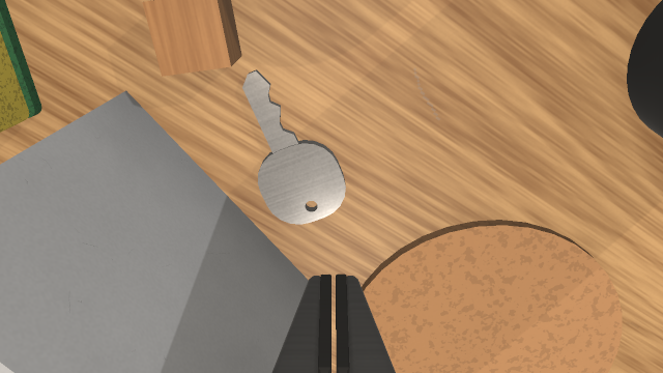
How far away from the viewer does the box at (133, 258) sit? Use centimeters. 10.7 cm
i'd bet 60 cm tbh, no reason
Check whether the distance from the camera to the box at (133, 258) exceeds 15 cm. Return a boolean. False
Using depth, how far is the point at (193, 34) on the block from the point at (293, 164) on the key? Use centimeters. 4.9 cm
